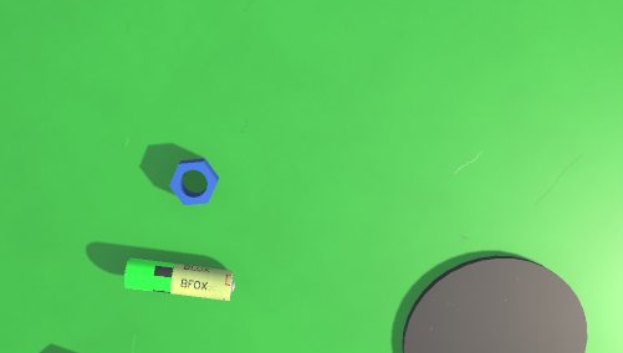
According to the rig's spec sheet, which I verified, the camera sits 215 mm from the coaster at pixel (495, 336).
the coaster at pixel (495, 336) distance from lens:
215 mm
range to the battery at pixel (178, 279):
192 mm
